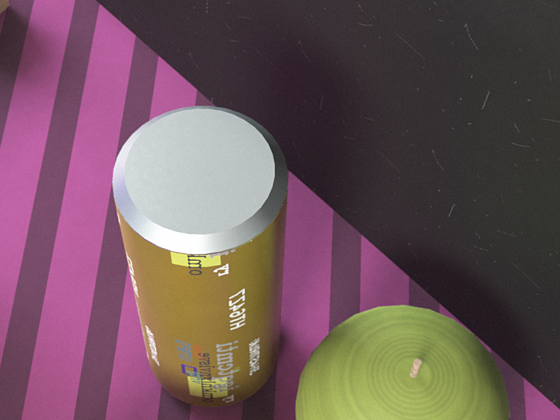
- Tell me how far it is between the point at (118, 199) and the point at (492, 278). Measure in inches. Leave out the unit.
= 6.1
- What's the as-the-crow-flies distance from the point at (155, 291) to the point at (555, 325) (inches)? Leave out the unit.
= 5.8
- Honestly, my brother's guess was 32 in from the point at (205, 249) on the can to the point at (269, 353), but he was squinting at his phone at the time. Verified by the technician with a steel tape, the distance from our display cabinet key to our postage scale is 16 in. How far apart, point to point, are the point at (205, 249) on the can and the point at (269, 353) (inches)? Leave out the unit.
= 4.1
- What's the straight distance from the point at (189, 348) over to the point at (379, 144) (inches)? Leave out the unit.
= 4.1
